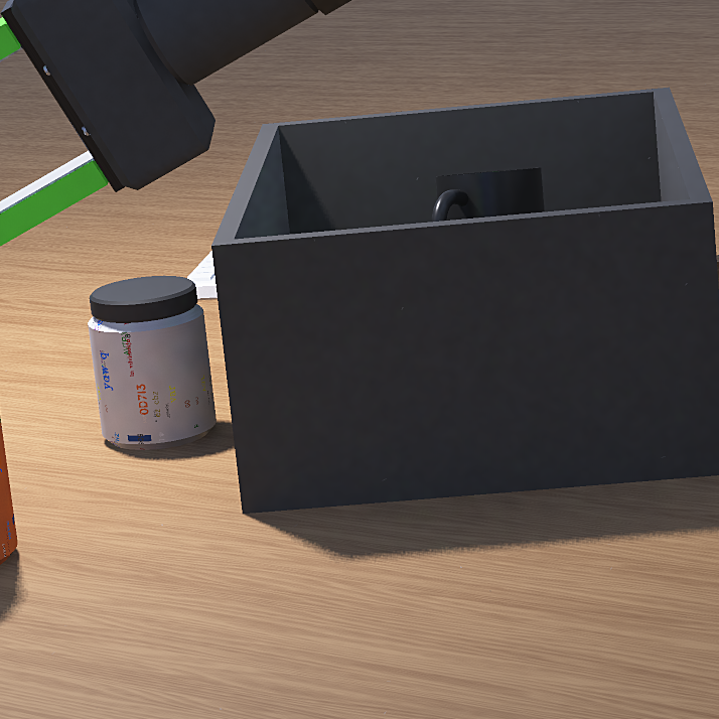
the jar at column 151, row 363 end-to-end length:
0.12 m
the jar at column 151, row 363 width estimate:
0.08 m
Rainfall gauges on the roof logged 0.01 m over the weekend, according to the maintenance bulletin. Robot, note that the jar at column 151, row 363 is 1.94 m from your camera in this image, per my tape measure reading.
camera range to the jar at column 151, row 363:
1.94 m
